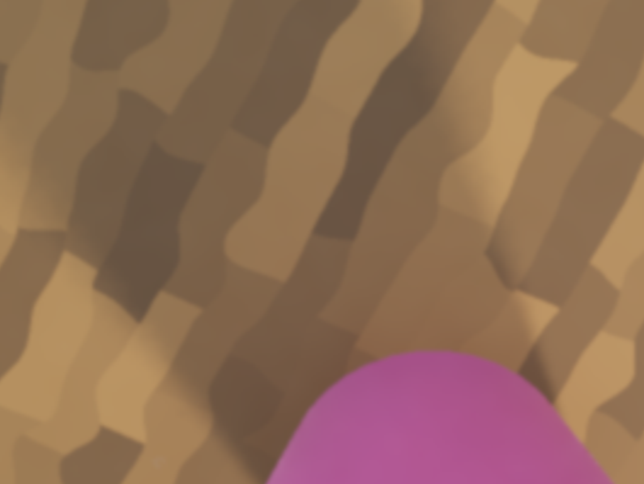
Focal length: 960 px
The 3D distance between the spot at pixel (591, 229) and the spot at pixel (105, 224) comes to 8 centimetres.
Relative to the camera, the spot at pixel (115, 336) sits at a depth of 17 centimetres.
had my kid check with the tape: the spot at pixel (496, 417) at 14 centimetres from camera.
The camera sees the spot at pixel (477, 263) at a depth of 17 centimetres.
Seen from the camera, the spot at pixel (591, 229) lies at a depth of 17 centimetres.
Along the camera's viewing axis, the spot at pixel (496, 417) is 14 centimetres out.
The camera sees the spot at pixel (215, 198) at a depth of 17 centimetres.
